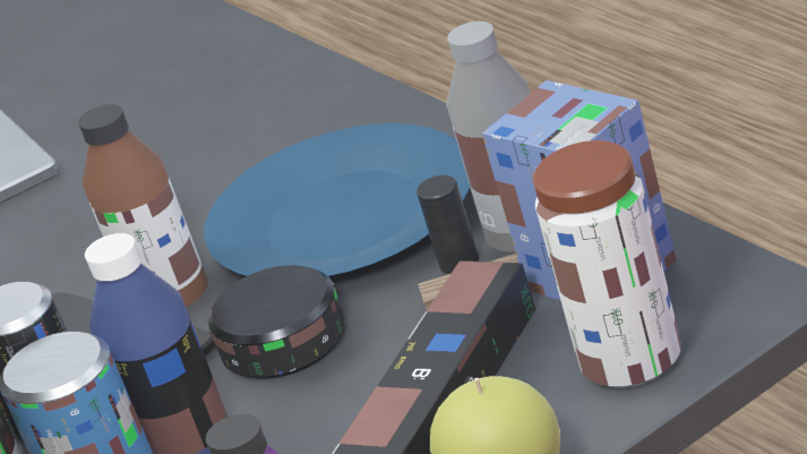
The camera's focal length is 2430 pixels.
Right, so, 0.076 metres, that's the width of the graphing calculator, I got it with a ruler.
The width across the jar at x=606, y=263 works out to 0.06 metres.
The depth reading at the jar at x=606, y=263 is 1.42 metres.
